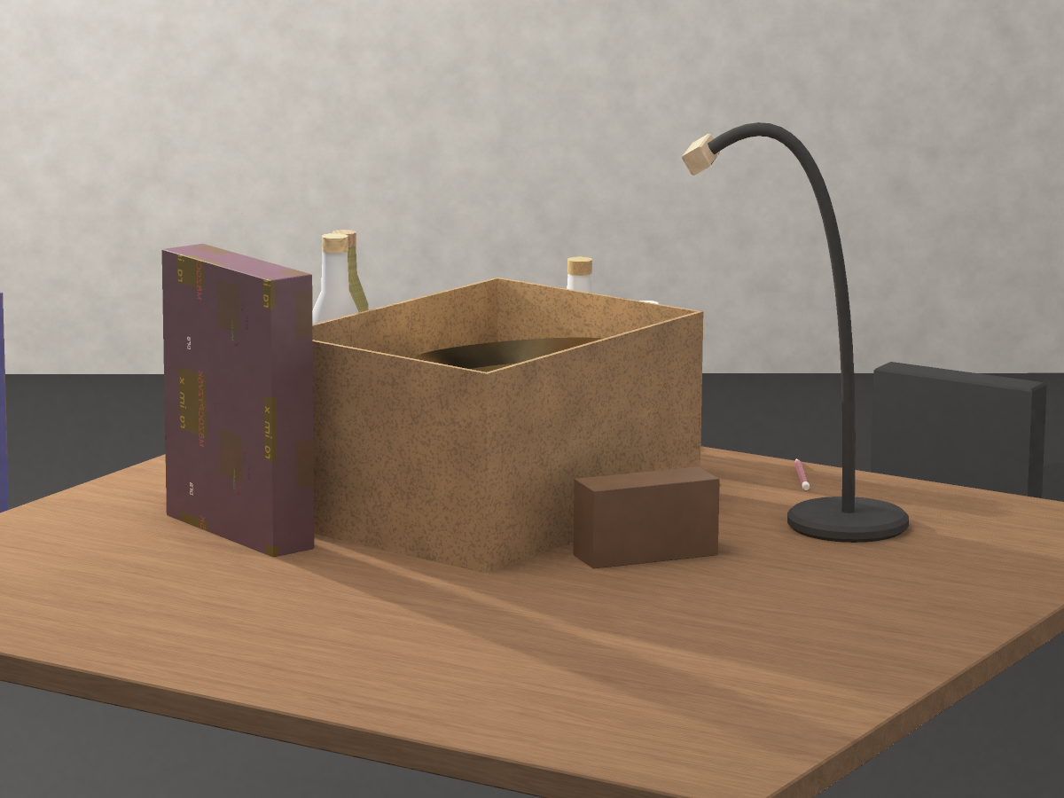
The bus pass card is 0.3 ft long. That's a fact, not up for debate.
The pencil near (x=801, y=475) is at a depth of 13.5 ft.
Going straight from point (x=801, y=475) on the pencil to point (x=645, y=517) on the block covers 1.3 ft.
